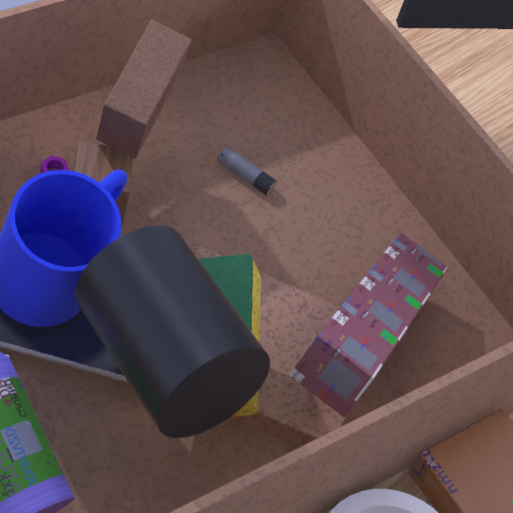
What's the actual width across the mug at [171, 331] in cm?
7.4
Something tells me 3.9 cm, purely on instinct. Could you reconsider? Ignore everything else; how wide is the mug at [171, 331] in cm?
7.4
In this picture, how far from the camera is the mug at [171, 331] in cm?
82.2
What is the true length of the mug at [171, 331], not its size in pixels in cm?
12.6
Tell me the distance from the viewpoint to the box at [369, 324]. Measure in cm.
95
